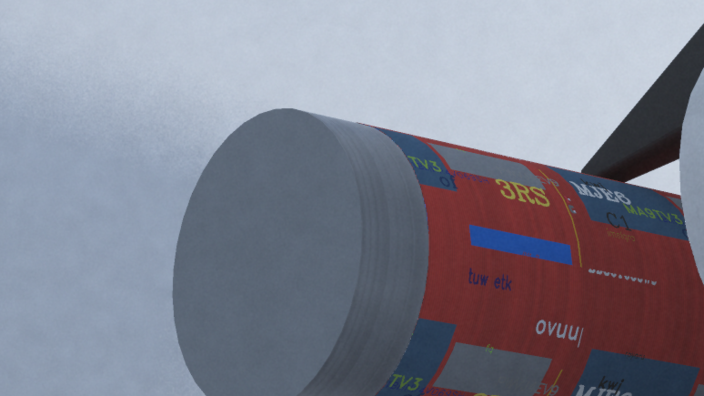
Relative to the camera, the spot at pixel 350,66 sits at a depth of 2.05 metres.
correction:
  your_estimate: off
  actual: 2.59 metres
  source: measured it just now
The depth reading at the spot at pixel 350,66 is 2.59 metres.
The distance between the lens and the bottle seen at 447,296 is 0.69 metres.
